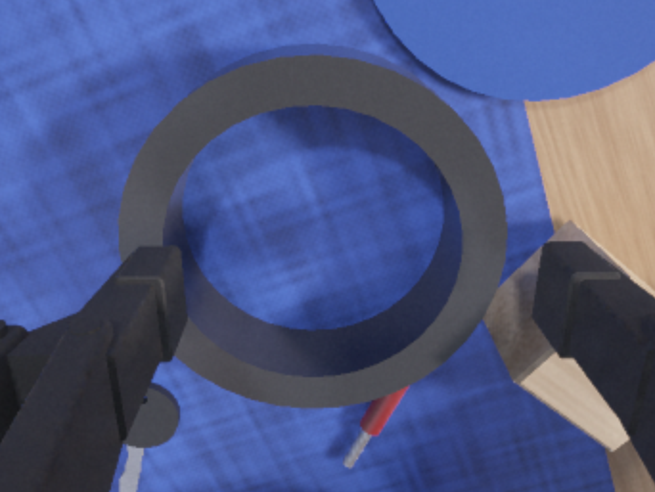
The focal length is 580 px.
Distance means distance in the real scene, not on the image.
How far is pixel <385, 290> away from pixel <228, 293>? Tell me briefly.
Between pixel <385, 290> and pixel <228, 293>, the distance is 4.8cm.

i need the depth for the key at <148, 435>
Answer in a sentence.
The key at <148, 435> has a depth from the camera of 19.9cm.

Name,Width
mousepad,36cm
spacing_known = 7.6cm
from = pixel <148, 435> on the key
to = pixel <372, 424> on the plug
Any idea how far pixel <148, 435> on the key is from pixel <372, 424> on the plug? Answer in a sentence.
Between pixel <148, 435> on the key and pixel <372, 424> on the plug, the distance is 7.6cm.

